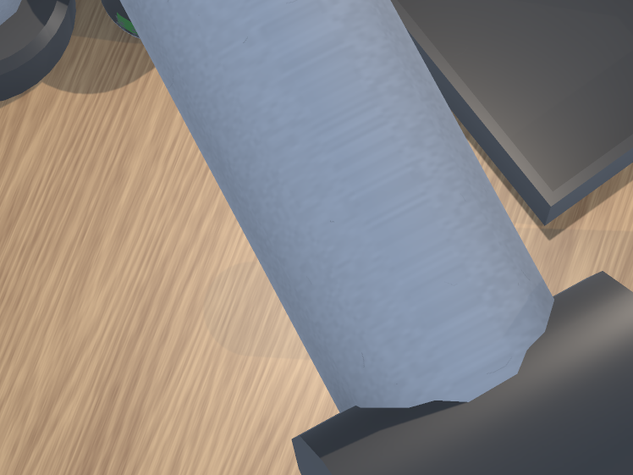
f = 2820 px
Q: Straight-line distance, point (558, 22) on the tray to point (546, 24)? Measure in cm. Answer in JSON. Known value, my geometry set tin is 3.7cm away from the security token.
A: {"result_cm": 0.5}
